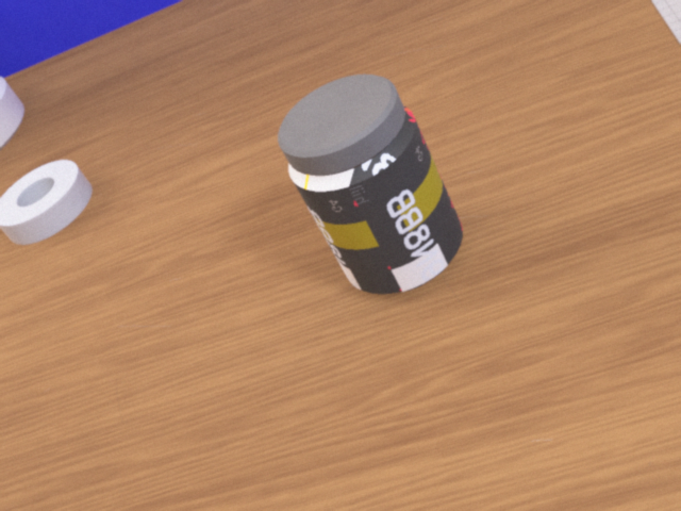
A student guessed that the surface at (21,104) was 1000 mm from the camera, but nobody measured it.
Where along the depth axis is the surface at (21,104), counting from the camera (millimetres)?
857
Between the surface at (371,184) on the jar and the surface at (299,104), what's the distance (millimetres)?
61
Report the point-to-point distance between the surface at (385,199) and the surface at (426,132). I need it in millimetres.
151
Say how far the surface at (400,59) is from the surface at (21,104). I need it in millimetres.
388
